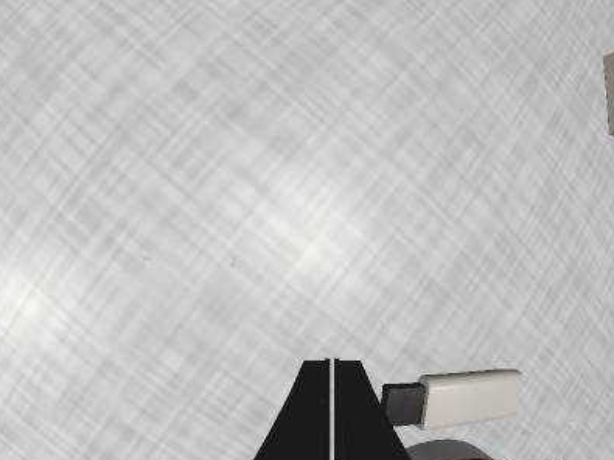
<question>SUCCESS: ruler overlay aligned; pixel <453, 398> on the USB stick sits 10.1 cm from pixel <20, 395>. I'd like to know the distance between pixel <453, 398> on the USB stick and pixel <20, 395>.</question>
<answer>10.1 cm.</answer>
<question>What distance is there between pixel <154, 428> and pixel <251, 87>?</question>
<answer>About 7.8 cm.</answer>
